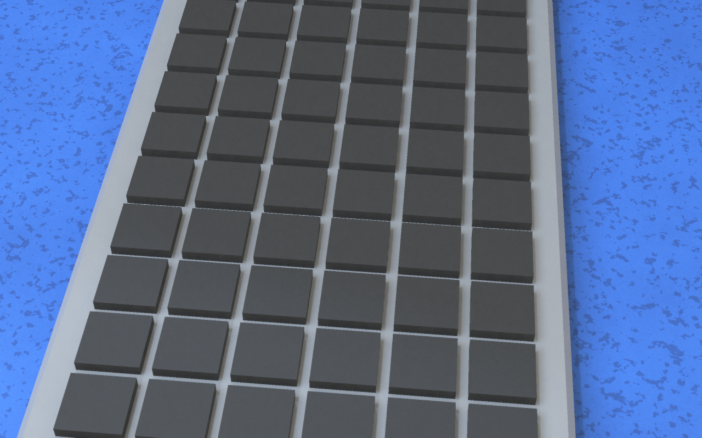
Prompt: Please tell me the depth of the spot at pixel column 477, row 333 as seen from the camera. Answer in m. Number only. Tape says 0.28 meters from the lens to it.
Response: 0.28

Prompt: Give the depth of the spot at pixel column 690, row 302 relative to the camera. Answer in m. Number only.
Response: 0.307

